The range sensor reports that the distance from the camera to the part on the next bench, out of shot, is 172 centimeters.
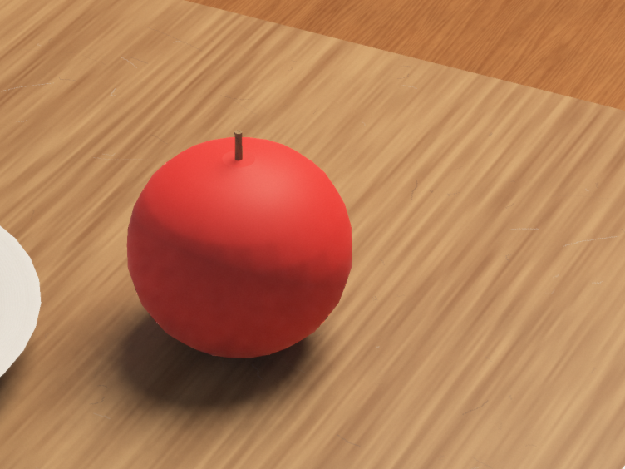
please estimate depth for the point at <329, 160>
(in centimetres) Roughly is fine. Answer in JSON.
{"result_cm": 96}
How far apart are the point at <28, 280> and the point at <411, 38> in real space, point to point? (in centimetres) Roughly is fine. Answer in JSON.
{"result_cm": 177}
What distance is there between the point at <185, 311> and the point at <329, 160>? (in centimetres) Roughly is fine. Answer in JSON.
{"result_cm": 15}
